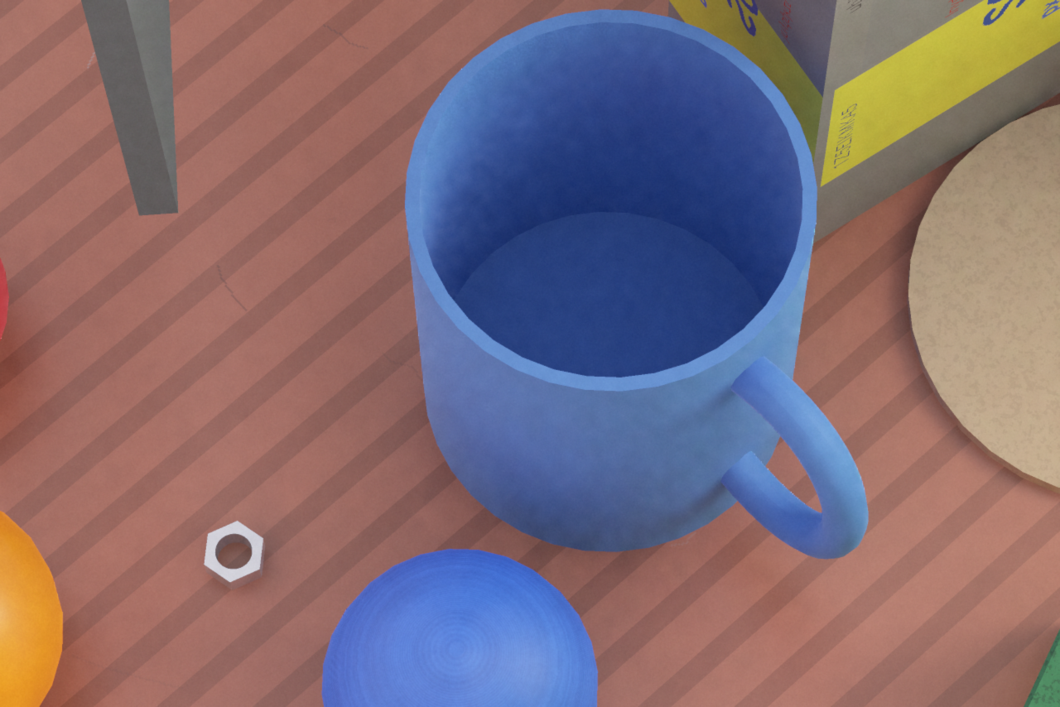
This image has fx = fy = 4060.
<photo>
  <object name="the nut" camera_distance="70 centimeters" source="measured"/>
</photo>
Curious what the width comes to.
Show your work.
Distance from the camera = 70.0 cm (your figure)
Opposite edges: (205, 568), (264, 542)
Apparent size = sqrt((264 - 205)^2 + (568 - 542)^2) = 64 px
Real size = distance from the camera * apparent size / focal length = 70.0 * 64 / 4060 = 1.1 cm
